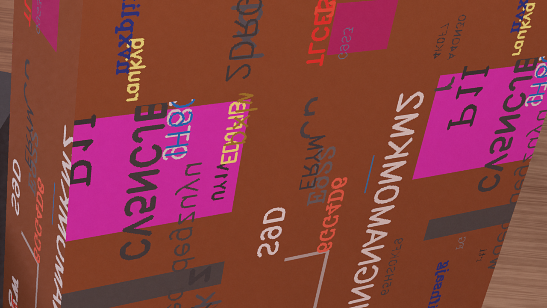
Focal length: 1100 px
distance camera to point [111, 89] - 0.304 m
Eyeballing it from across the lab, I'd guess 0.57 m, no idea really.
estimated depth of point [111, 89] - 0.304 m
